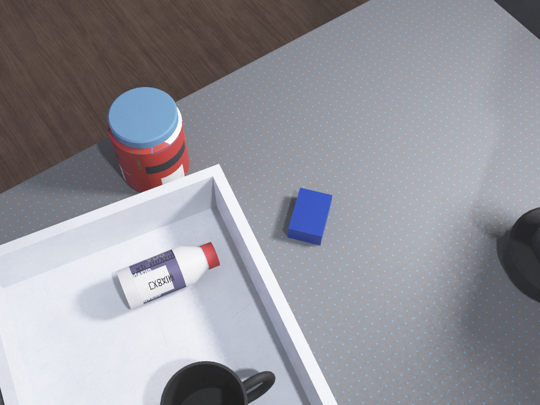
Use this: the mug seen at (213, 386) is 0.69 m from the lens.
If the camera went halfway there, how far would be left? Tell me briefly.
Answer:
It works out to 0.345 m.
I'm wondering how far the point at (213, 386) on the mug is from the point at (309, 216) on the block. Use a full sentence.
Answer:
Going straight from the point at (309, 216) on the block to the point at (213, 386) on the mug covers 0.213 m.
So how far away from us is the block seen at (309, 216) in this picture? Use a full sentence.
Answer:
Along the camera's viewing axis, the block seen at (309, 216) is 0.774 m out.
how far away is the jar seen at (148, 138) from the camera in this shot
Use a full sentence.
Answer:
In camera coordinates, the jar seen at (148, 138) has a depth of 0.723 m.
